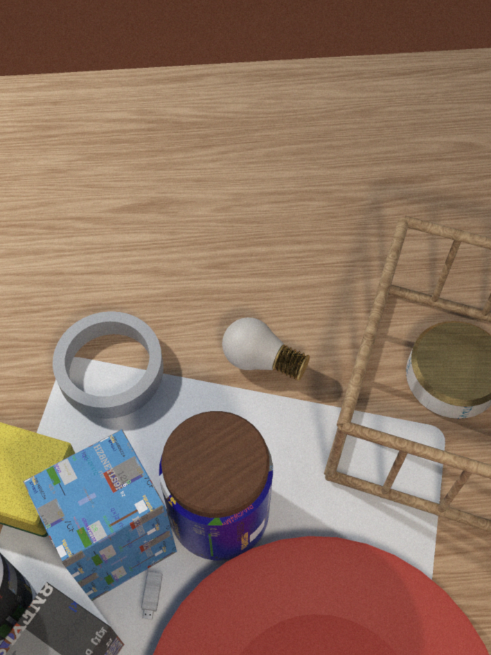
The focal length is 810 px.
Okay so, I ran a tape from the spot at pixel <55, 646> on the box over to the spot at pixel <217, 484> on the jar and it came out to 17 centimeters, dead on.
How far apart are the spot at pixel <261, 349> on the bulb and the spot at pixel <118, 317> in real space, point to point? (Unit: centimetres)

It comes to 15.1 centimeters.

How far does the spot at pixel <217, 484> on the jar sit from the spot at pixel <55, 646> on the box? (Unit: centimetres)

Straight line: 17 centimeters.

